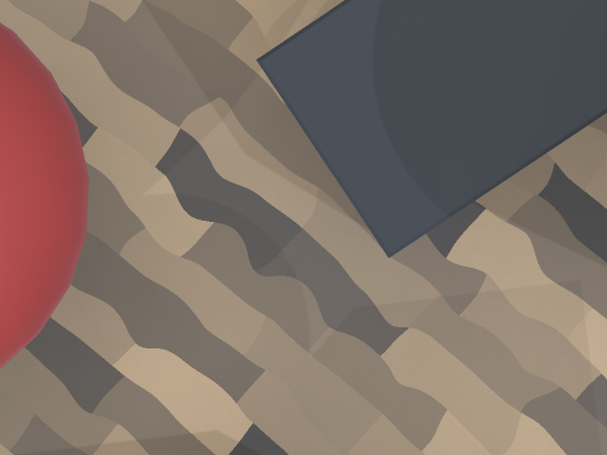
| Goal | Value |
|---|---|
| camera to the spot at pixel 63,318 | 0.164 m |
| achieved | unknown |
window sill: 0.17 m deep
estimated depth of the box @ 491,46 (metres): 0.305
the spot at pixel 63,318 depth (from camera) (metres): 0.357
